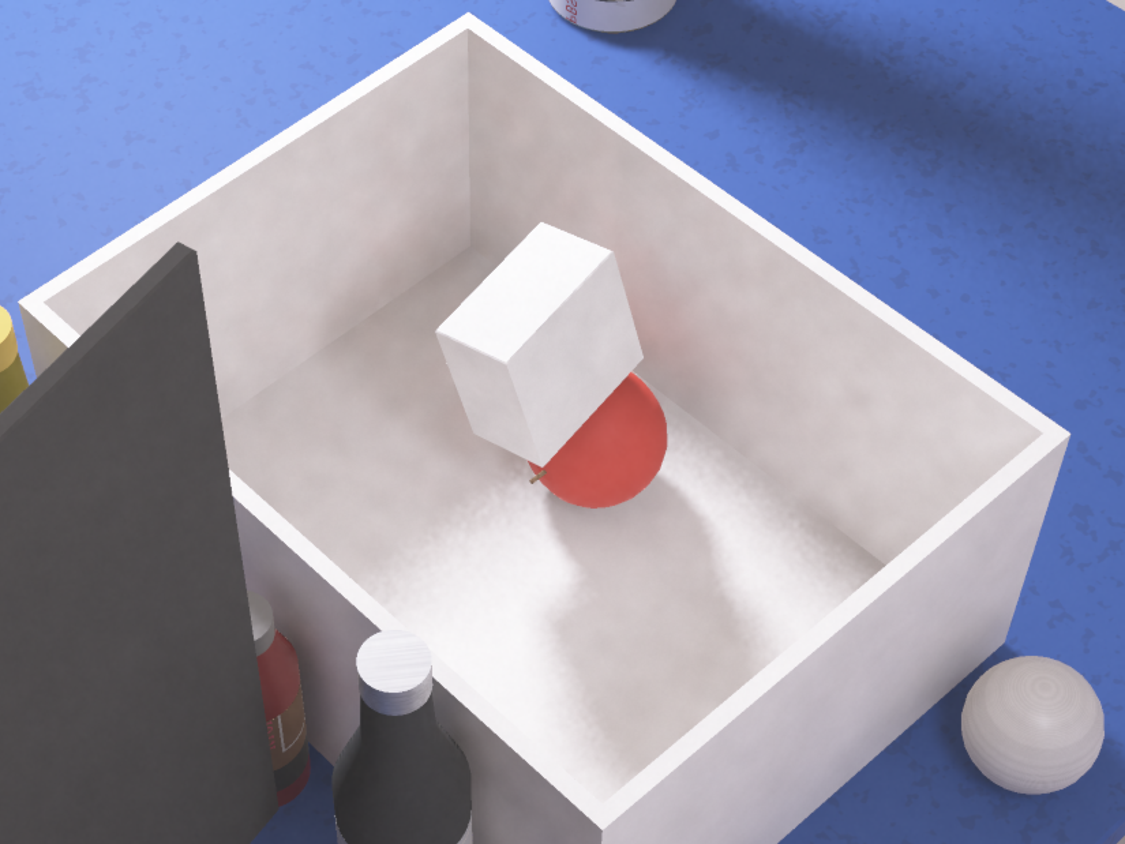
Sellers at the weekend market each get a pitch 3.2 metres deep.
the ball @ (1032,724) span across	0.06 metres.
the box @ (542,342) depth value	1.13 metres.
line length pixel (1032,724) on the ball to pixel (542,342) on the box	0.29 metres.
